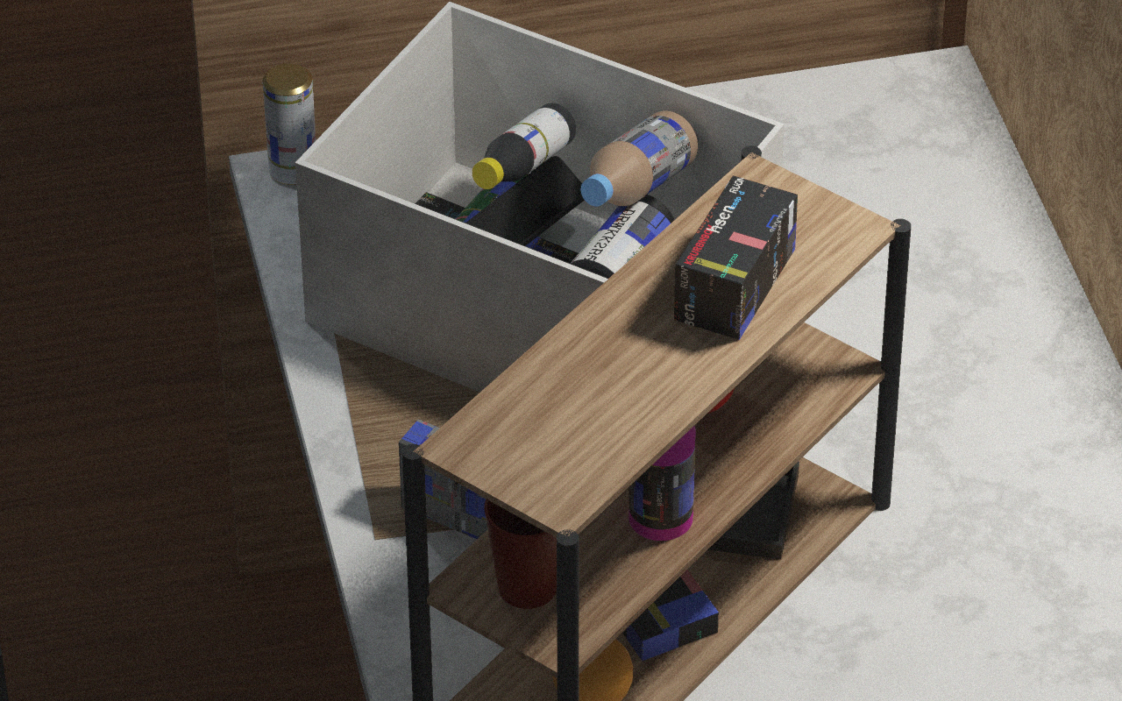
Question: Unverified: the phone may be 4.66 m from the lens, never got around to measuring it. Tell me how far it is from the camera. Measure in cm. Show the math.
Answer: Actual size ≈ 10.4 cm
Edges: (495, 234), (573, 173)
Size in pixels = √((573 − 495)² + (234 − 173)²) = 99 px
Focal length ≈ 4070 px
Distance = focal length × actual size ÷ size in pixels = 4070 × 10.4 ÷ 99 = 427.6 cm
